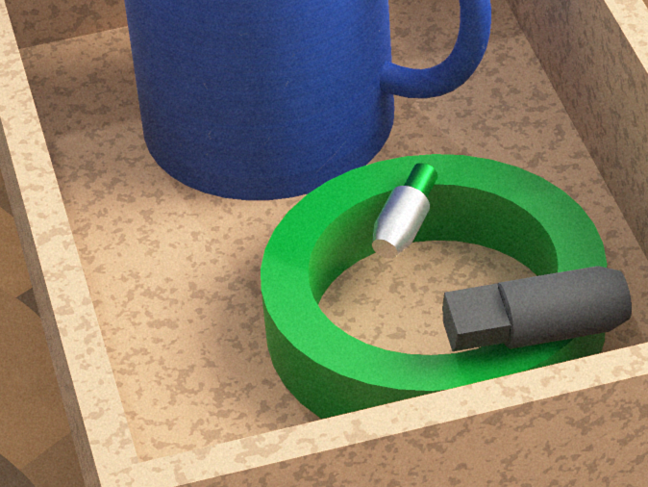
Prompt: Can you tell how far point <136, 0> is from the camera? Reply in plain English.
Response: 0.805 meters.

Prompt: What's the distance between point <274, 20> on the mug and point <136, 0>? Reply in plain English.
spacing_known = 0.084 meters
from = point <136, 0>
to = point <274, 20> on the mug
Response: I get 0.084 meters.

